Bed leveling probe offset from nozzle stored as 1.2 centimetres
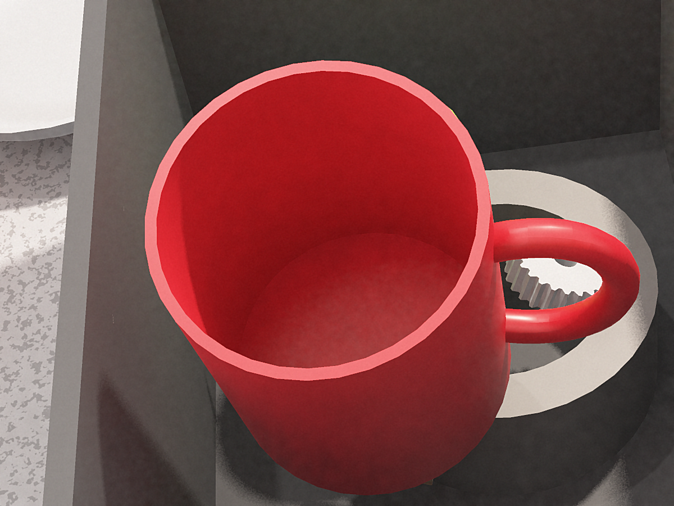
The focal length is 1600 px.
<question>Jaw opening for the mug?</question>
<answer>9.1 centimetres</answer>
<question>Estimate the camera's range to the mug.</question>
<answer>49.6 centimetres</answer>
